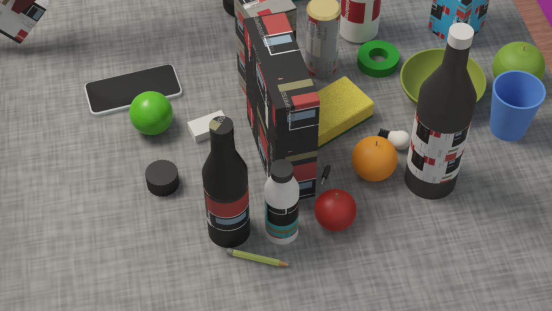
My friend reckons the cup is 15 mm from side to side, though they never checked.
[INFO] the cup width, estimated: 71 mm.
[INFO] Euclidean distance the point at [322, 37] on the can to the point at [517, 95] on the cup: 312 mm.
